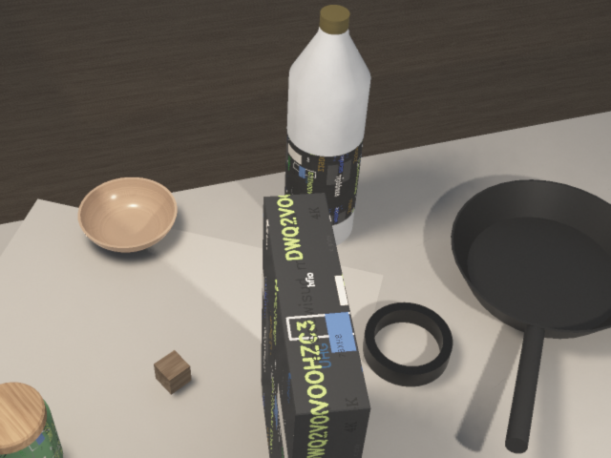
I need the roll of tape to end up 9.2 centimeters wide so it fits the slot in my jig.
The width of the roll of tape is 9.6 centimeters.
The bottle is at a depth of 94.3 centimeters.
